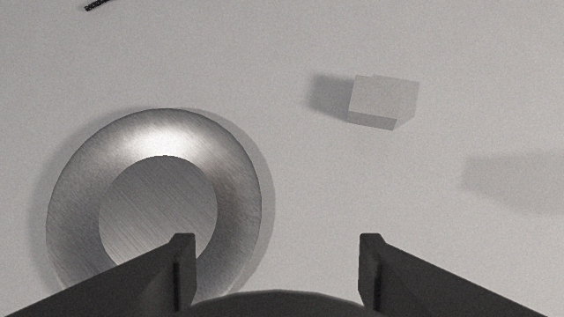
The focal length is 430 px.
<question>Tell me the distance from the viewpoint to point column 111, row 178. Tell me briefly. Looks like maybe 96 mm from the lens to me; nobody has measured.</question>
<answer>384 mm, roughly.</answer>
